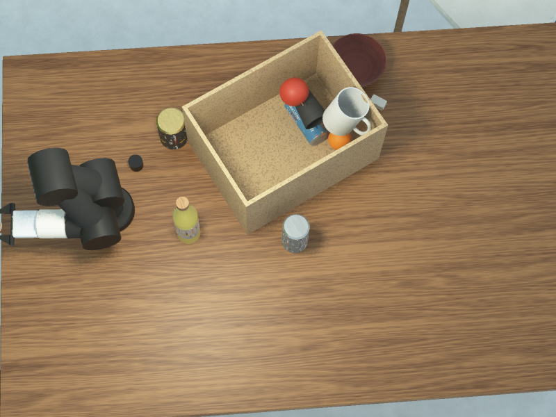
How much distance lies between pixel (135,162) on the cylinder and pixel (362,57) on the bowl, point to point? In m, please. 0.67 metres
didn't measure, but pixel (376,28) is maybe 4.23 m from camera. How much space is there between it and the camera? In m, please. 3.95 metres
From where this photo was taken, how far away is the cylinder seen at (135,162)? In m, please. 2.75 metres
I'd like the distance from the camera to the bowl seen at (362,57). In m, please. 2.88 metres
